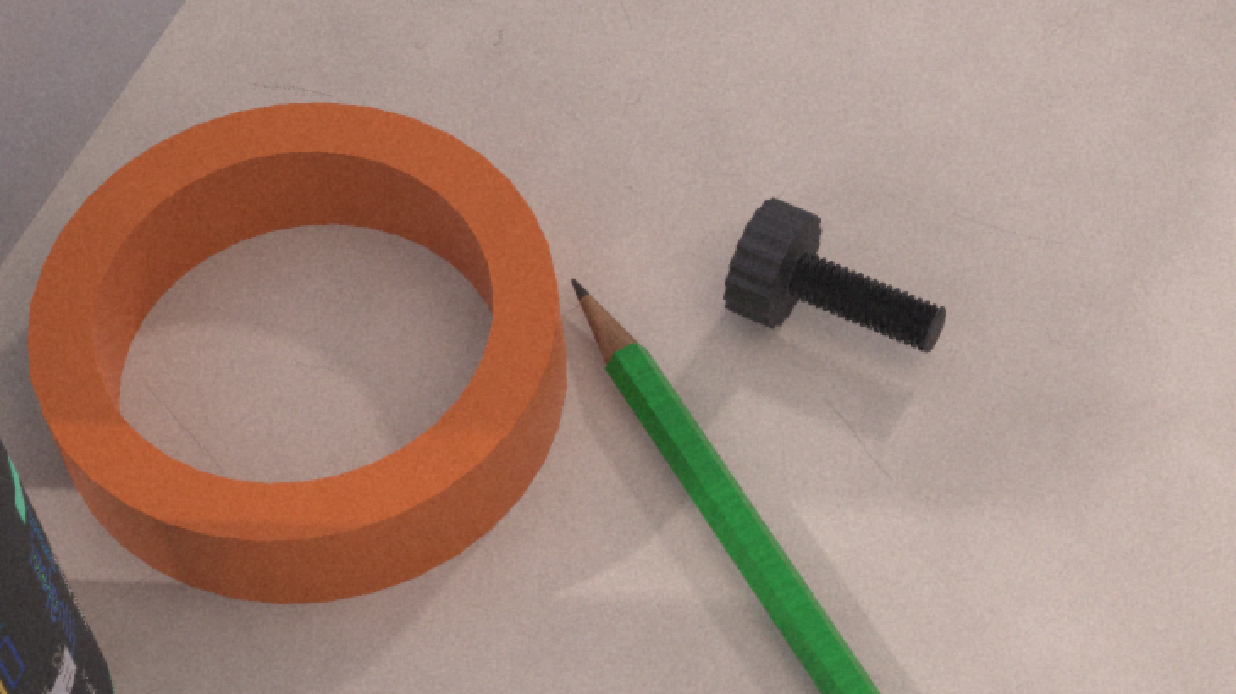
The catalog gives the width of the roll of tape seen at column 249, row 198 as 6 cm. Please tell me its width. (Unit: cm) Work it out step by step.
Real size = 6.0 cm (your figure)
No estimate is needed, so the answer is 6.0 cm.
